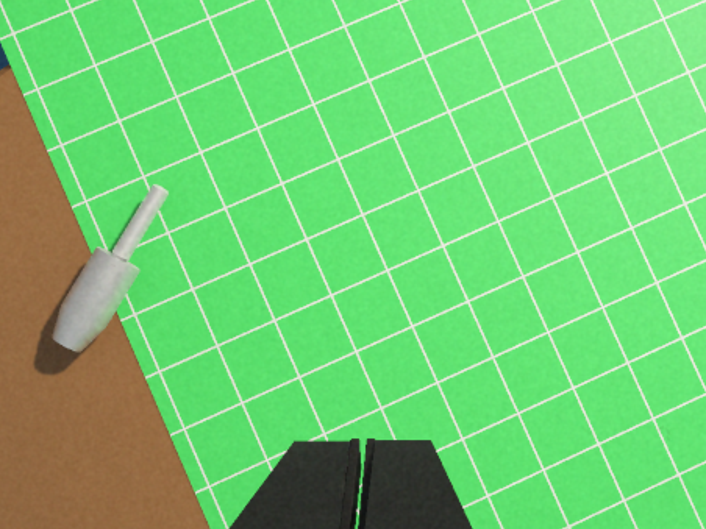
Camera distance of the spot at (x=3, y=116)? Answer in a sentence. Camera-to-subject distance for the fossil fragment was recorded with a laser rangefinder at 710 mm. Seen from the camera, the spot at (x=3, y=116) lies at a depth of 217 mm.
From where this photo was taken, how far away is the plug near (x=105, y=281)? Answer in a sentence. Along the camera's viewing axis, the plug near (x=105, y=281) is 204 mm out.
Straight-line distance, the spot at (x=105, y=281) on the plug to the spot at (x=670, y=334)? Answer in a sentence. Between the spot at (x=105, y=281) on the plug and the spot at (x=670, y=334), the distance is 126 mm.
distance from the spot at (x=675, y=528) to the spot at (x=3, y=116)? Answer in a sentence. Measured point to point, the spot at (x=675, y=528) and the spot at (x=3, y=116) are 177 mm apart.
